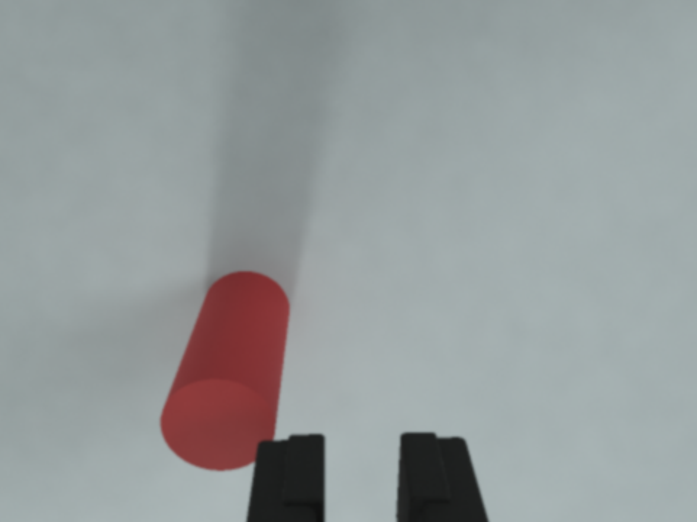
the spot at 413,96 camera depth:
19.2 cm
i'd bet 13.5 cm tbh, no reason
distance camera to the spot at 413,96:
19.2 cm
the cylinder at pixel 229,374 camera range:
16.3 cm
